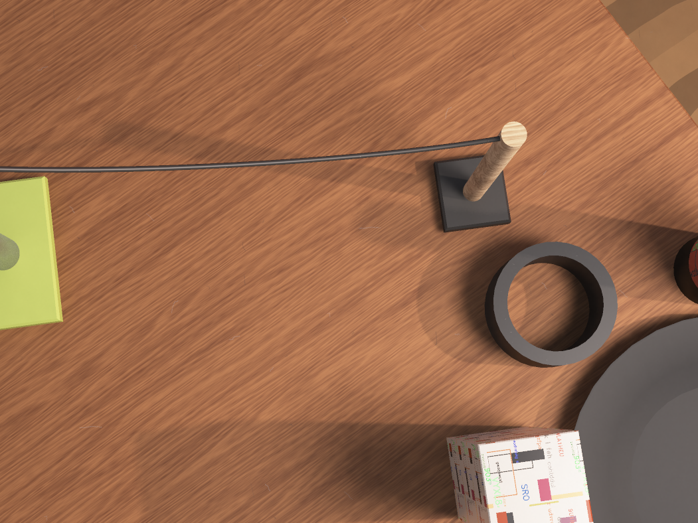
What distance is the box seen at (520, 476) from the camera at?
29.9 inches.

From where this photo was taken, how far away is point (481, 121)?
Maybe 38.6 inches.

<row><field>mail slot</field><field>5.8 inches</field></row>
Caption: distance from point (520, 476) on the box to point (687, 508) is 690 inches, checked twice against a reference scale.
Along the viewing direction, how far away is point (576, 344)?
It's about 36.8 inches away.

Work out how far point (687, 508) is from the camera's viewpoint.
Point (687, 508) sits about 36.9 inches away.

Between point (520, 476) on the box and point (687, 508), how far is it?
Roughly 9.7 inches. The 690 inches figure must have the wrong number or unit.

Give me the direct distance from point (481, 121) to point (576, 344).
About 8 inches apart.

